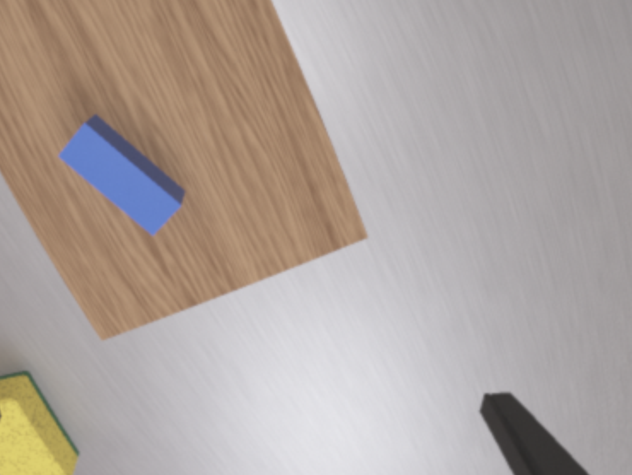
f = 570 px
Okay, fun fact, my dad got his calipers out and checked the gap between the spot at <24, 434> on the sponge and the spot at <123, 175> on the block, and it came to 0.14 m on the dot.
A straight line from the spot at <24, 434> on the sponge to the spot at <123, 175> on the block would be 0.14 m long.
